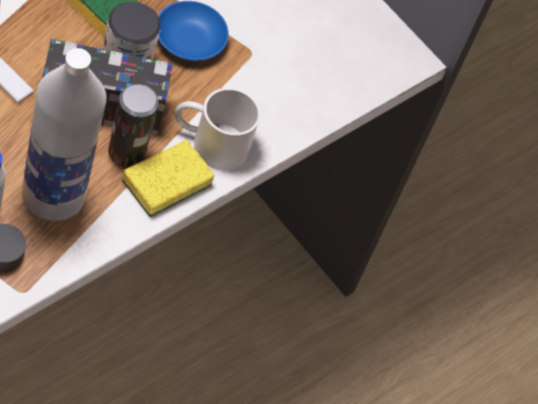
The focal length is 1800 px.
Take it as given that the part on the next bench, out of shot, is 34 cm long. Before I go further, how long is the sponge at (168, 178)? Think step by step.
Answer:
Depth ~ 246.8 cm
Opposite edges: (133, 195), (203, 160)
Size in pixels = sqrt((203 - 133)**2 + (195 - 160)**2) = 78 px
Physical size = depth * size in pixels / focal length = 246.8 * 78 / 1800 = 10.7 cm
